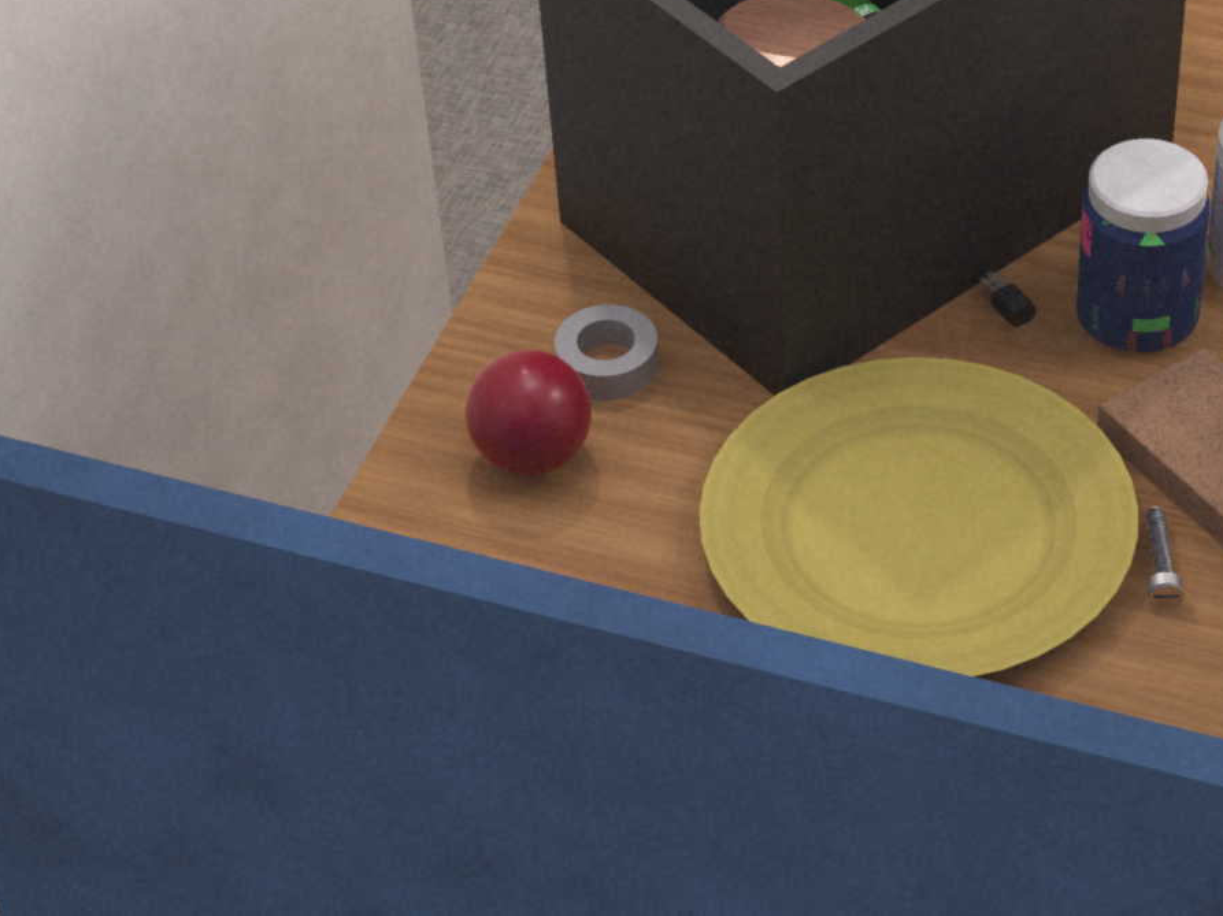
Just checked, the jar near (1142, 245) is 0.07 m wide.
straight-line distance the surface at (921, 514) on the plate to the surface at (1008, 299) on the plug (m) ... 0.17
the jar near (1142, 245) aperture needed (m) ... 0.07
